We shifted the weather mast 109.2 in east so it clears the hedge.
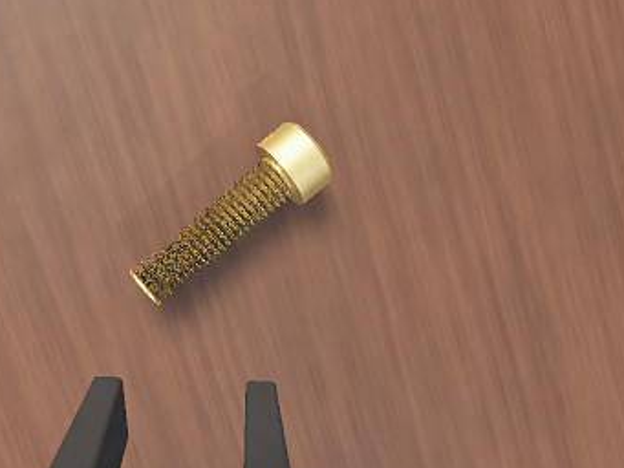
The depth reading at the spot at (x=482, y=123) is 7.1 in.
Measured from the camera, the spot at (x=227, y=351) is 6.4 in away.
